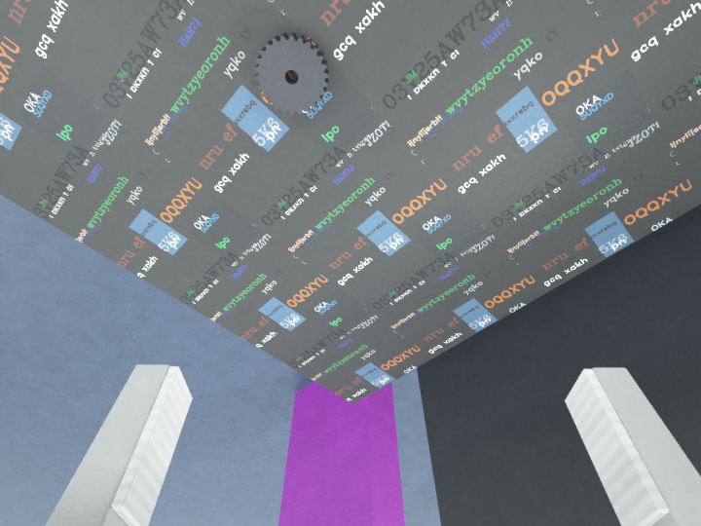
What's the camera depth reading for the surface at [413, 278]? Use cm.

41.4 cm

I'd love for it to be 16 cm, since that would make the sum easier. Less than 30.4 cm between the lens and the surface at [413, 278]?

No

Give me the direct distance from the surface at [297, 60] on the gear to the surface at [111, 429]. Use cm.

26.1 cm

